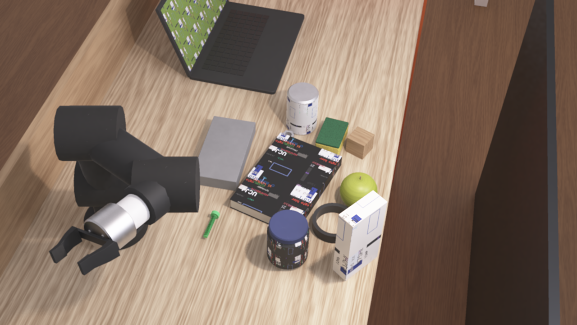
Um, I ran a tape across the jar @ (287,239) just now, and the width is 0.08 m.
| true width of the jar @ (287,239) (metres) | 0.08 |
